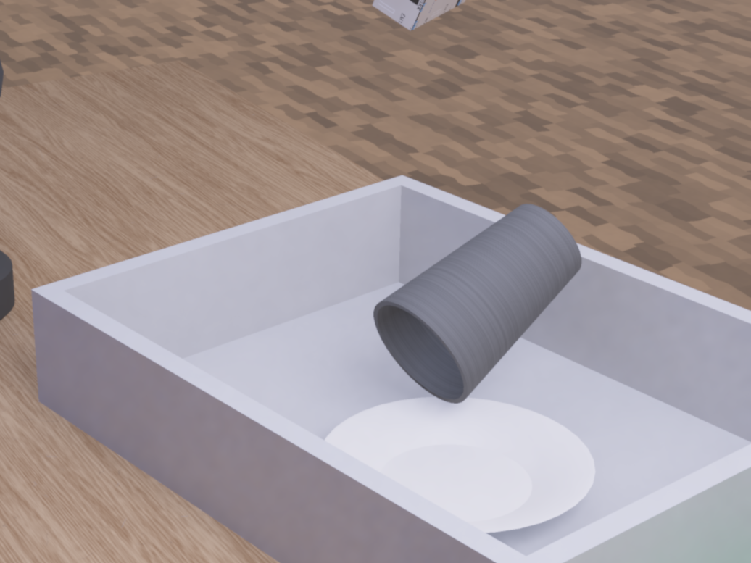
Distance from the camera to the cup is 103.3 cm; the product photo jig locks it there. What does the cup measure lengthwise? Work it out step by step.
Depth = 103.3 cm (given)
Endpoints: (404, 370), (545, 210)
Size in the image = sqrt((545 - 404)^2 + (370 - 210)^2) = 213 px
Focal length: about 1770 px
Actual size = depth * size in the image / focal length = 103.3 * 213 / 1770 = 12.4 cm
